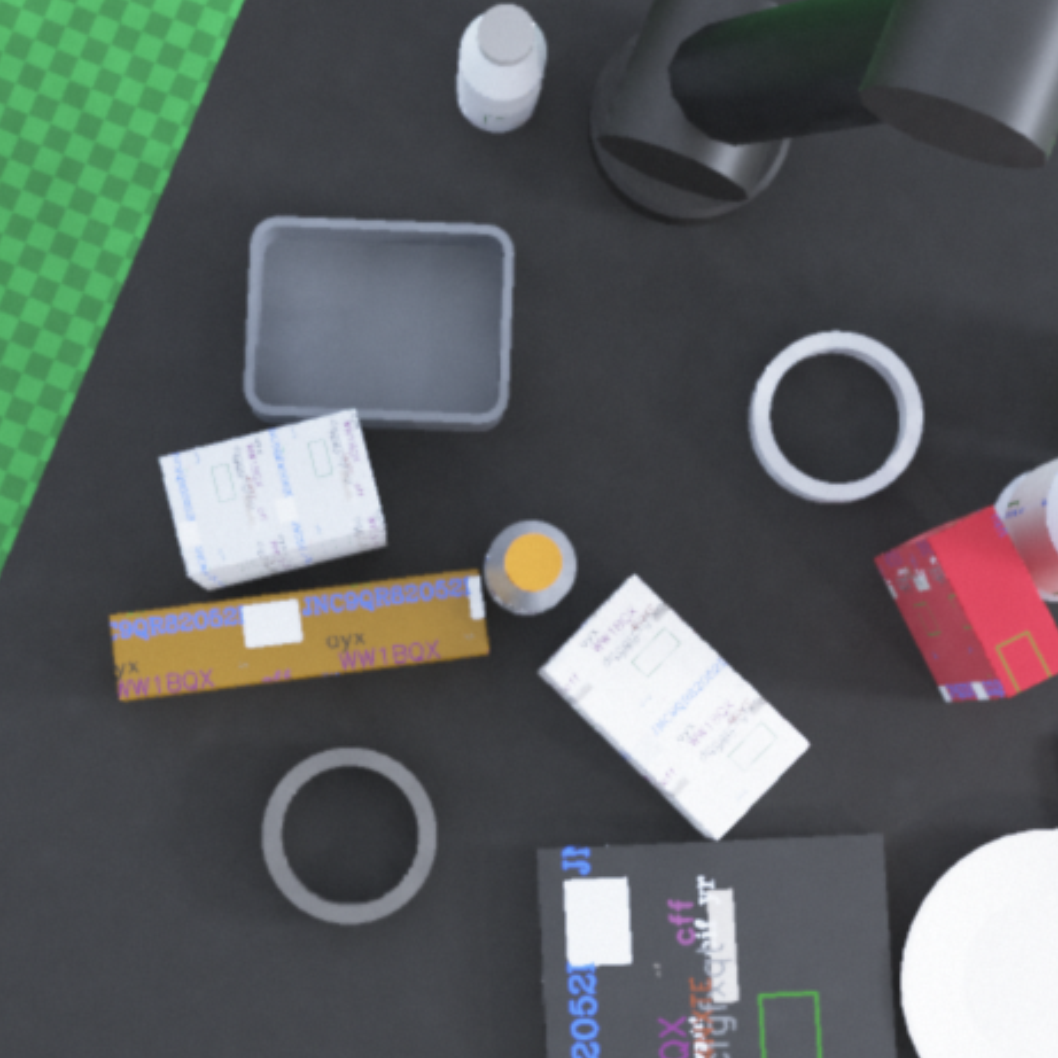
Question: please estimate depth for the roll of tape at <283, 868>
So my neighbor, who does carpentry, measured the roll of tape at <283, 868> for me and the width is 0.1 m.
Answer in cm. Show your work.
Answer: True size: about 10.0 cm (your figure)
Endpoints: (262, 835), (434, 835)
Apparent size = 434 - 262 = 172 px
Focal length: about 3040 px
Depth = focal length * true size / apparent size = 3040 * 10.0 / 172 = 176.7 cm
